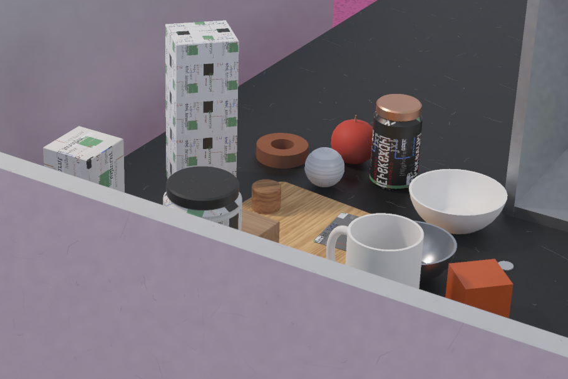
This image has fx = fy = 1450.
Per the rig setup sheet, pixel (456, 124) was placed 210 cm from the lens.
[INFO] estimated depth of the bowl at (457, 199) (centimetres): 187
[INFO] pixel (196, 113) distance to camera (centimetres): 182
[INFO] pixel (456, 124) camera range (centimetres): 210
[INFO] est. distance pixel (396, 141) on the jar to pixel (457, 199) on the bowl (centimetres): 11
